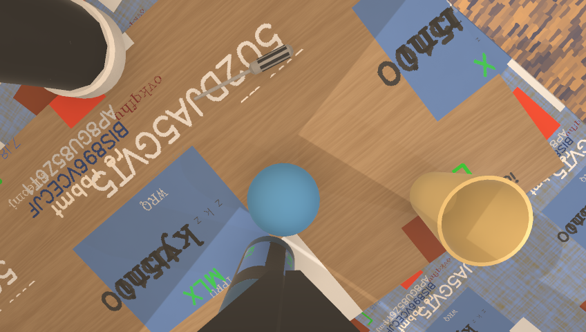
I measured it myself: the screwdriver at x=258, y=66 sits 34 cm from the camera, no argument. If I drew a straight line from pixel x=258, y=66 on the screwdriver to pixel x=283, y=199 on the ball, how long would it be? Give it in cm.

about 16 cm

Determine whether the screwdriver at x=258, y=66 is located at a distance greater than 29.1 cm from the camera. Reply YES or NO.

YES

